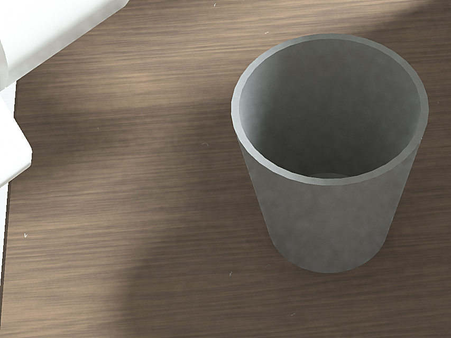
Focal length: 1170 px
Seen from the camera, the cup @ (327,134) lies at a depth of 506 millimetres.
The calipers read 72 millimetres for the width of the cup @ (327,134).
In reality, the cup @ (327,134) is 72 millimetres wide.
